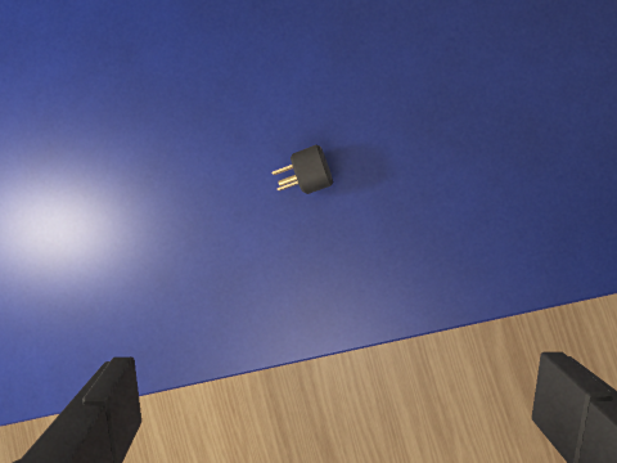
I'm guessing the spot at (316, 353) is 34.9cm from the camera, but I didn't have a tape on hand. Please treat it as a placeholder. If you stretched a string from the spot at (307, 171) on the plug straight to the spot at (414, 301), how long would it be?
approximately 12.1cm
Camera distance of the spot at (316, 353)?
approximately 32.6cm
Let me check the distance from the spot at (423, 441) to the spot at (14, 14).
approximately 104.3cm
